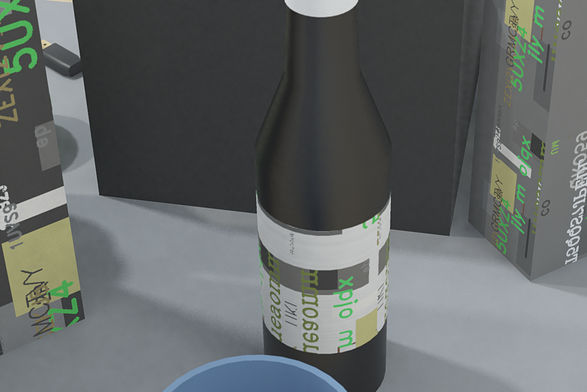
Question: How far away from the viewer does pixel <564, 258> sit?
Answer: 767 mm

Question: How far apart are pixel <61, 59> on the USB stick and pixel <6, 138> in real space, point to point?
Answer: 264 mm

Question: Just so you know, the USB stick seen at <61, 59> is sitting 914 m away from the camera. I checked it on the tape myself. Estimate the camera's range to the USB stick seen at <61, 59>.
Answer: That 914 m doesn't fit this picture. I'd estimate 914 mm.

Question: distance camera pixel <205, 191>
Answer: 808 mm

